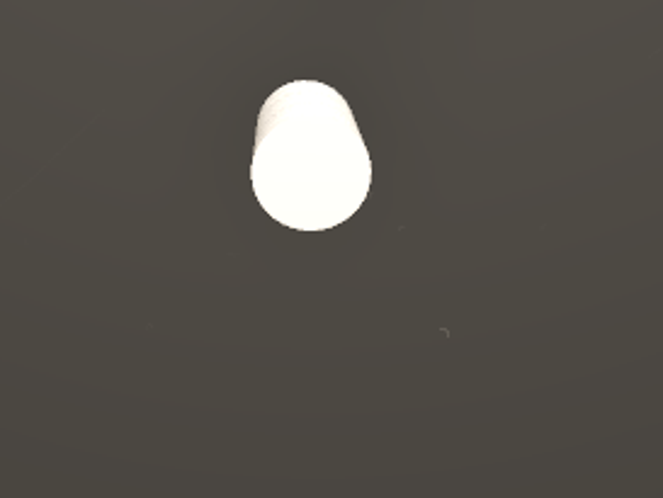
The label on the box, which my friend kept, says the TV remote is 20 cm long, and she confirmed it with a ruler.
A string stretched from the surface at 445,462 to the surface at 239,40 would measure 16 cm.
